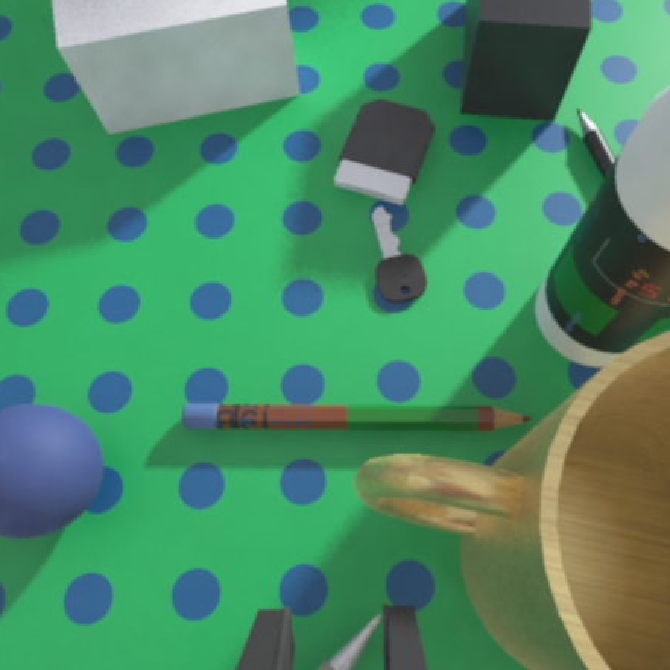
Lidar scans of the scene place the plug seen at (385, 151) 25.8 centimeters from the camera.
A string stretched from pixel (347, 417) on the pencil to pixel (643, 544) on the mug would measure 10.9 centimeters.
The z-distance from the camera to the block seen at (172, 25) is 23.5 centimeters.
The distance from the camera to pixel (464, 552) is 19.6 centimeters.
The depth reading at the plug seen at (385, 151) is 25.8 centimeters.
